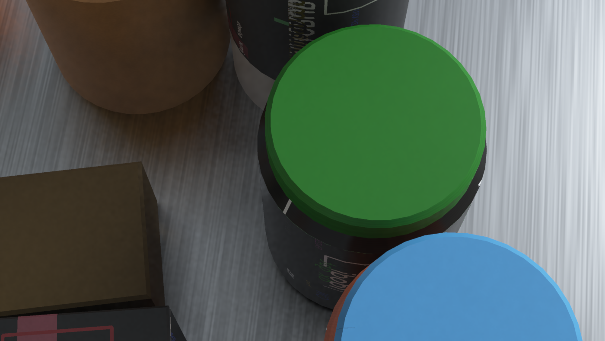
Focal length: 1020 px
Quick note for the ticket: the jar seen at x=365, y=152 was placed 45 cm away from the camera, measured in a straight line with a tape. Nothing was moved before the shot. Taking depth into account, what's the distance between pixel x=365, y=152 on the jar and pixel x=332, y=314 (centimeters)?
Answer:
7.2 cm
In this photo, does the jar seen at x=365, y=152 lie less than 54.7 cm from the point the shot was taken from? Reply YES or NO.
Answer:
YES
